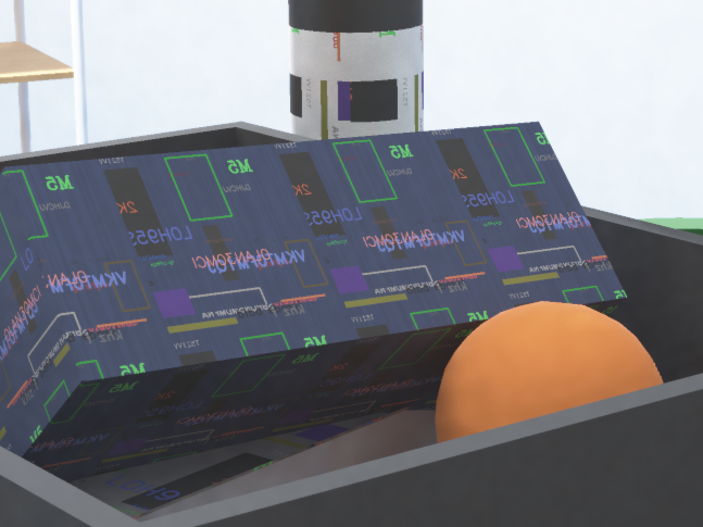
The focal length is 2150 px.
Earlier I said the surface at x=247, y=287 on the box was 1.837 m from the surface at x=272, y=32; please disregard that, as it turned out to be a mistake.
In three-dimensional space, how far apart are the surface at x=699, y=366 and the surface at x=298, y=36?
0.289 m
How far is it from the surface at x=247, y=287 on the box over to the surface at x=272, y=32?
3.572 m
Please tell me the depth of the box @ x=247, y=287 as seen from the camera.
0.625 m
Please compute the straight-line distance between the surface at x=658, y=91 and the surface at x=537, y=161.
3.241 m
